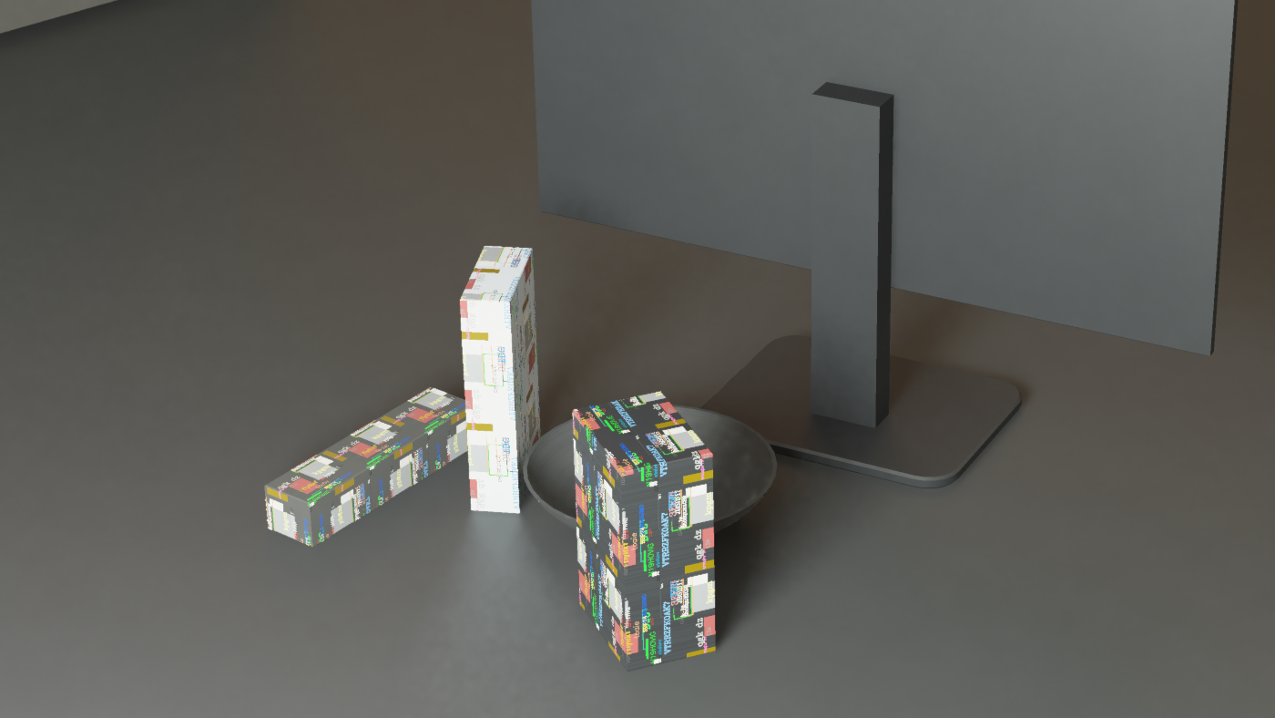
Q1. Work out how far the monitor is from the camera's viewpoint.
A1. around 2.43 metres

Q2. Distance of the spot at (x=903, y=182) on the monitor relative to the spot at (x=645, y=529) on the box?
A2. around 0.4 metres

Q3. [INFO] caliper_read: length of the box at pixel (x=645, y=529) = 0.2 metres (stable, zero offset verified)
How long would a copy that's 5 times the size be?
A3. 1 metre

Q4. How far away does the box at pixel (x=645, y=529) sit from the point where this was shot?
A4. around 2.35 metres

